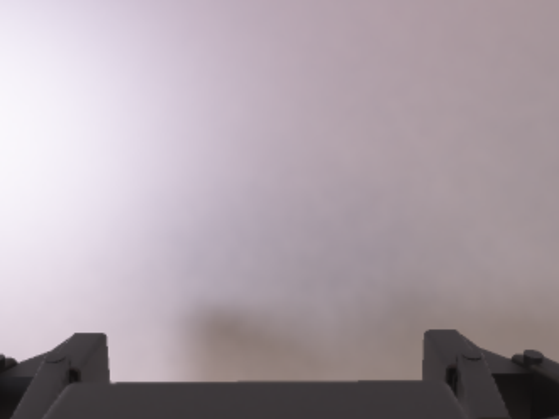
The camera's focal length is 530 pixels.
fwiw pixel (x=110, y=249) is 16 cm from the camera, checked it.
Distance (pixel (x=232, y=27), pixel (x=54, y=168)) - 7 cm
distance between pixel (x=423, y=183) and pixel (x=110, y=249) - 10 cm
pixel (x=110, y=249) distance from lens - 16 cm
